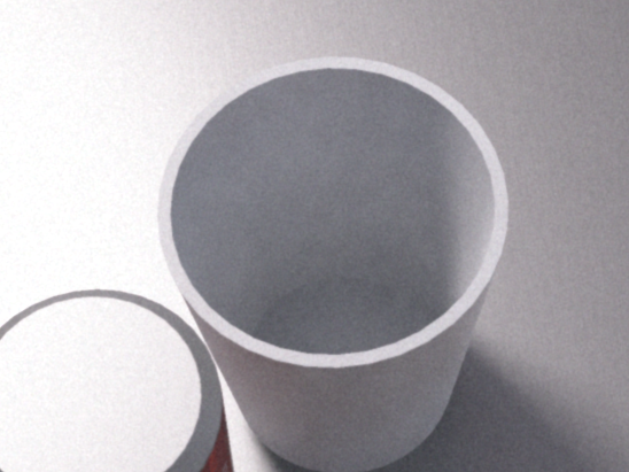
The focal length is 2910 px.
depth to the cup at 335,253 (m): 0.733
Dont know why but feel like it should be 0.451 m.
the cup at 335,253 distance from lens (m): 0.733
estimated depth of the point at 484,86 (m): 0.77
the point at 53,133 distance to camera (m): 0.768
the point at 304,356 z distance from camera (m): 0.639
